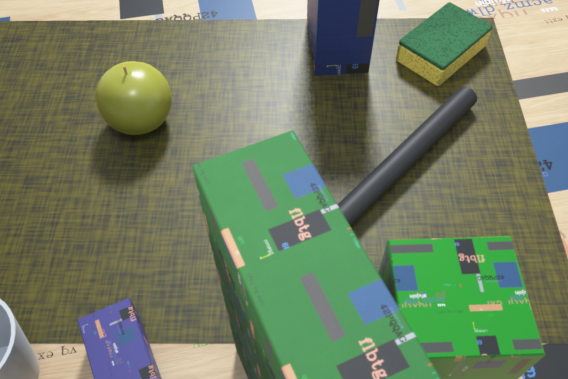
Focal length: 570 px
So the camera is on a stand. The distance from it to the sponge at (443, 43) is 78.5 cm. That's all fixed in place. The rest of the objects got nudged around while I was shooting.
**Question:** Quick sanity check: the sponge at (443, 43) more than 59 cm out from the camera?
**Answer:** yes

